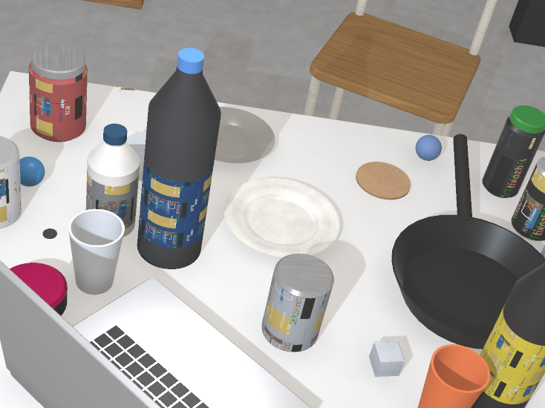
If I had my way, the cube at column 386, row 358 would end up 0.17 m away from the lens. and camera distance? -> Depth: 1.102 m.
